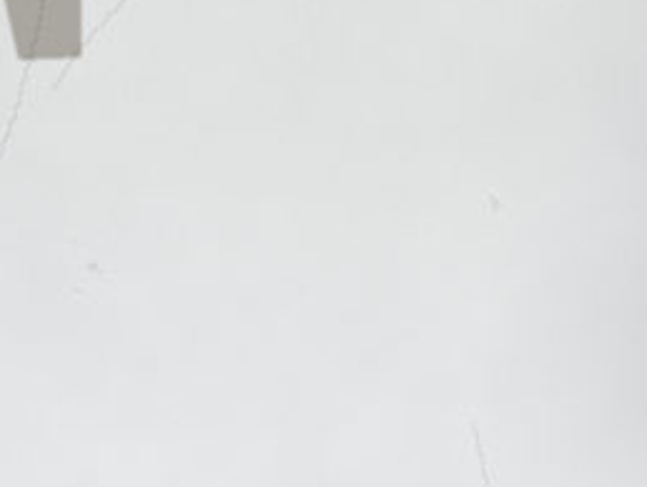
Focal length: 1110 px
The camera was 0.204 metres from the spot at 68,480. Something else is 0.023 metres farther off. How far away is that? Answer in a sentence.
It works out to 0.227 metres.
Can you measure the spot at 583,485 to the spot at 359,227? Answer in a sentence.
The straight-line distance between the spot at 583,485 and the spot at 359,227 is 0.064 metres.
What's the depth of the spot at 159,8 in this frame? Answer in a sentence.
The range from the camera to the spot at 159,8 is 0.183 metres.
